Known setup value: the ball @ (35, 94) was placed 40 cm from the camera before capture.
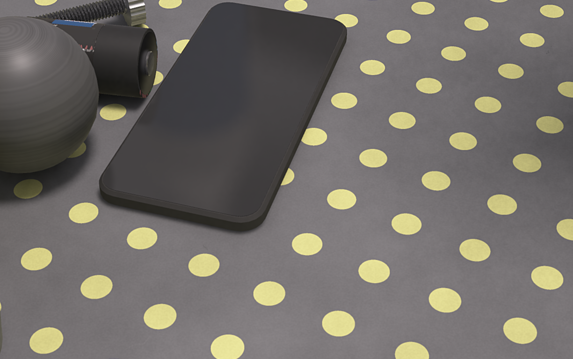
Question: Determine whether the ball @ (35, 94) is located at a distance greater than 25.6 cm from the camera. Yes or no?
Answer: yes

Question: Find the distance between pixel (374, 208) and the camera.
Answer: The z-distance from the camera to pixel (374, 208) is 42.5 cm.

